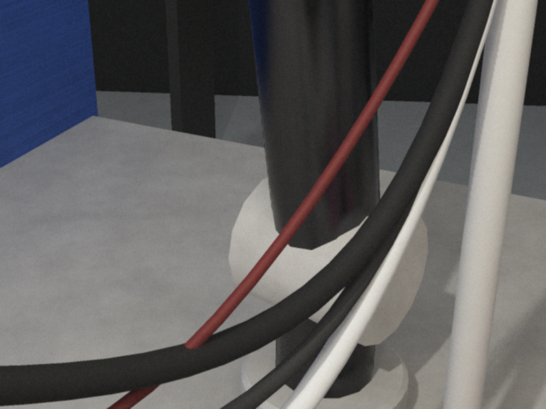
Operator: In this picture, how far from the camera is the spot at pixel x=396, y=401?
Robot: That's 64 cm.
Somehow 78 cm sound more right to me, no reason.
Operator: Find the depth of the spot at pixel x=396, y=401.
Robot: 64 cm from the camera.
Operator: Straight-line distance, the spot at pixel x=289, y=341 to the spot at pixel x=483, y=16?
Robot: About 31 cm apart.
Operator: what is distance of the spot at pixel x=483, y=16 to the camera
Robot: It's 39 cm away.
